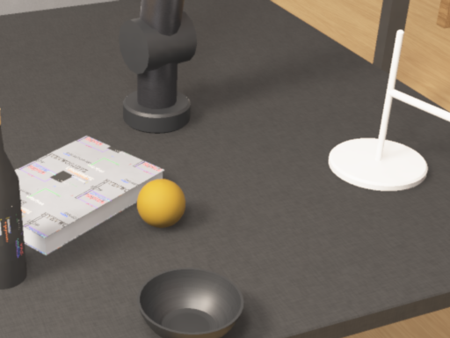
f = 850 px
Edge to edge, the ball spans 6.4 centimetres.
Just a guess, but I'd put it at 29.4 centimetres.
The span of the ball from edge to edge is 6.4 centimetres.
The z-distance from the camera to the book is 119.5 centimetres.
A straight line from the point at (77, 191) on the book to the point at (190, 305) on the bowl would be 27.3 centimetres long.
